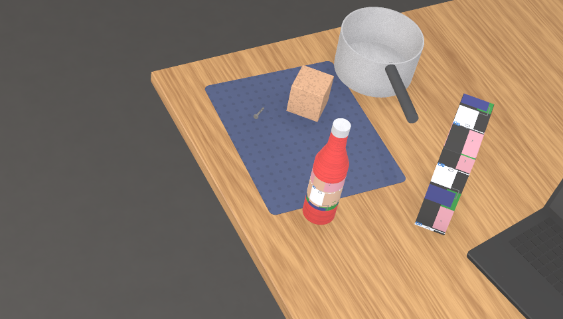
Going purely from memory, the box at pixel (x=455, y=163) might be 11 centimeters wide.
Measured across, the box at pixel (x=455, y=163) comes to 6 centimeters.
